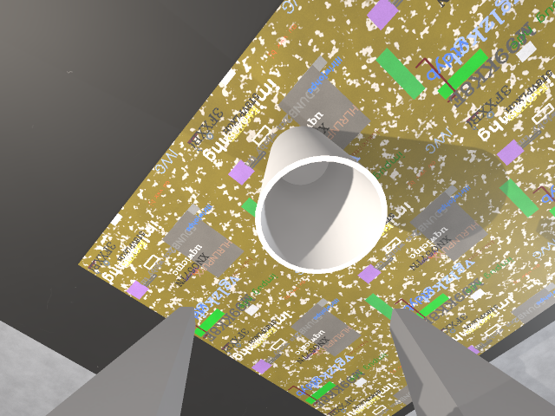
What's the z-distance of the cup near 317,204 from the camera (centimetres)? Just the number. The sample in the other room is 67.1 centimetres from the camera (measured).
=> 28
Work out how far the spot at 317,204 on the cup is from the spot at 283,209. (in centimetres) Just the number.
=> 2.9
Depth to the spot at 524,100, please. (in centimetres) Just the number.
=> 29.4
